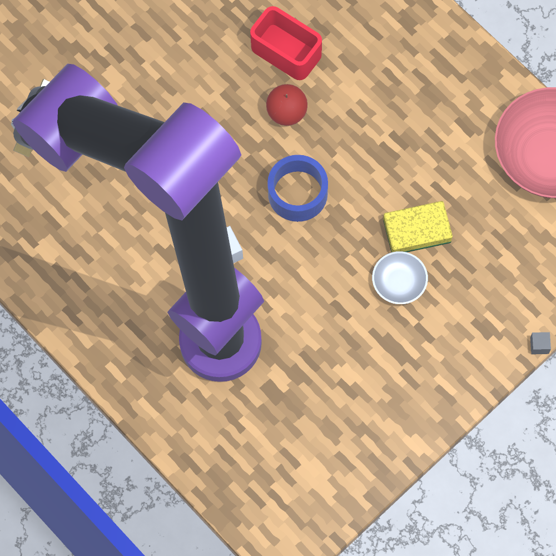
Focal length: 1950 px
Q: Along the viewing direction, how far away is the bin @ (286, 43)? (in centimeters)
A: It's 320 centimeters away.
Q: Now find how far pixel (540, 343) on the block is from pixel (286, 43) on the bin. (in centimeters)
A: Straight line: 65 centimeters.
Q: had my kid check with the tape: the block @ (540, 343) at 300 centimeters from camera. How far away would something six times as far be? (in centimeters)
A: Going by the figure you gave, it's 1800 centimeters.
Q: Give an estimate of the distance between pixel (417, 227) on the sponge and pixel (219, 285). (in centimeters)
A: It comes to 49 centimeters.
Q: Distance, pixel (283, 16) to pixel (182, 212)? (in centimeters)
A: 90 centimeters
